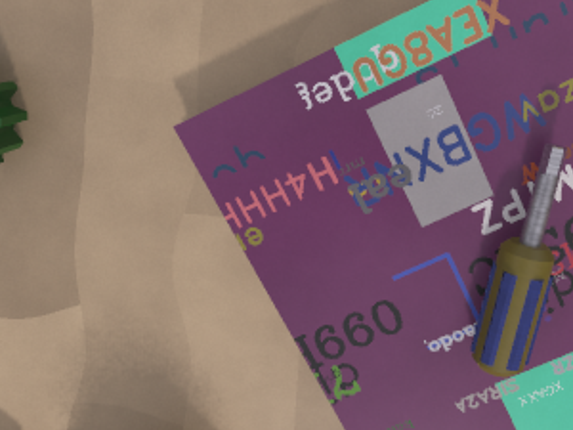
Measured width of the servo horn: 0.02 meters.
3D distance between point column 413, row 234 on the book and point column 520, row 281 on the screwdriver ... 0.04 meters.
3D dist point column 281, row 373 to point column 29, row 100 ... 0.14 meters.
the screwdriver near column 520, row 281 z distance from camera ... 0.23 meters.
